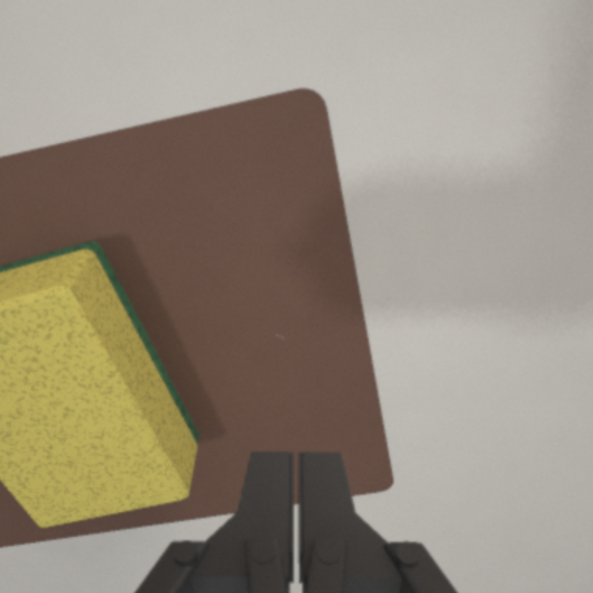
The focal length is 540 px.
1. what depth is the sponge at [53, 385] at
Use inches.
7.7 in
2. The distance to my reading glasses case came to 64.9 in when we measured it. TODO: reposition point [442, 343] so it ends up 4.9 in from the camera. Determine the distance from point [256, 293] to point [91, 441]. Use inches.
3.4 in
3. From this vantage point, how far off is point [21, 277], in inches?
7.6 in
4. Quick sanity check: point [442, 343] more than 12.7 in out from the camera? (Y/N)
N
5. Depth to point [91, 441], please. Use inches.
8.3 in
